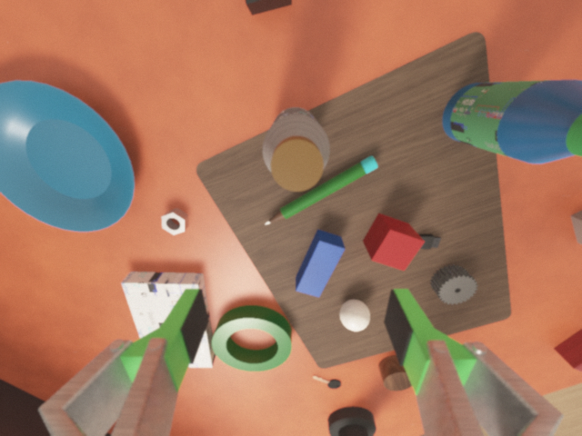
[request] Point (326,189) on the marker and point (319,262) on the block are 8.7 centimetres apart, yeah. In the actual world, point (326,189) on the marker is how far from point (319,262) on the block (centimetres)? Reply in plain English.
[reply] Straight-line distance, point (326,189) on the marker to point (319,262) on the block: 8.7 cm.
